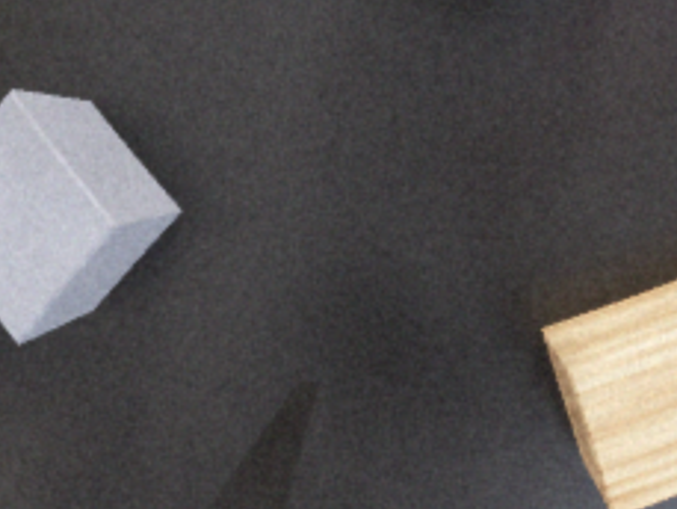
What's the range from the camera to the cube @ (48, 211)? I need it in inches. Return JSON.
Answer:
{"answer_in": 5.3}
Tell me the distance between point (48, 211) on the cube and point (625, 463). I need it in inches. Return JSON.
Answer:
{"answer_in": 5.1}
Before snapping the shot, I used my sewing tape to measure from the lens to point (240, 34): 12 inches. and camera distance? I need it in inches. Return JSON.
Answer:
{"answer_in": 12}
